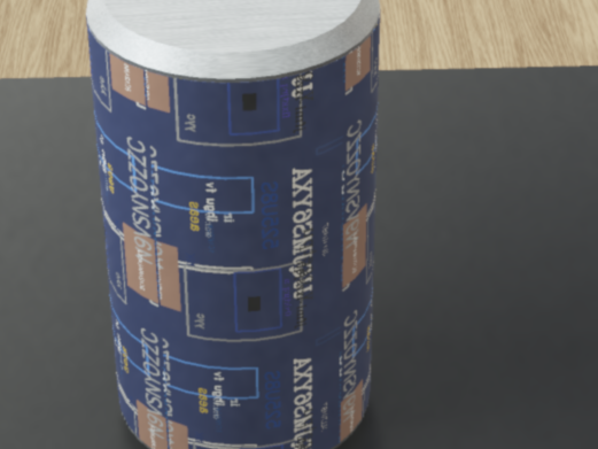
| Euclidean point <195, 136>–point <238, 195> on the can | 17 millimetres |
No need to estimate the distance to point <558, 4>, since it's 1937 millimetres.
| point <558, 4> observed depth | 1937 millimetres |
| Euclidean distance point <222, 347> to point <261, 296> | 17 millimetres |
